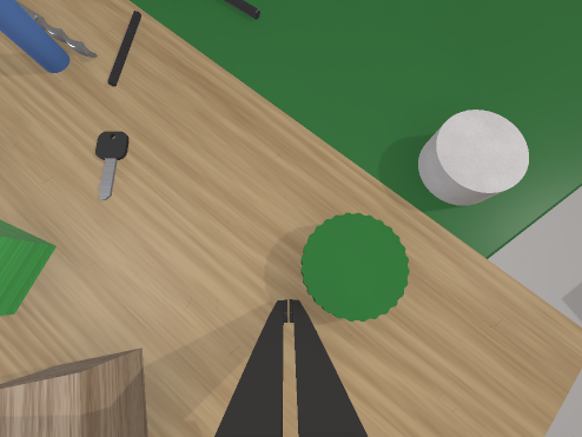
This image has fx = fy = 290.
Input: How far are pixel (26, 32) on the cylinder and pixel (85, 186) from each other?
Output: 10.5 cm
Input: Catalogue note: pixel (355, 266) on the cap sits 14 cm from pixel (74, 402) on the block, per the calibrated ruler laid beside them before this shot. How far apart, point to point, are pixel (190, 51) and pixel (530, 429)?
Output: 32.7 cm
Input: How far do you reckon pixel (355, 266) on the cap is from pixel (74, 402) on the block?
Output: 14 cm
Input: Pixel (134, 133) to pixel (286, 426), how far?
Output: 21.2 cm
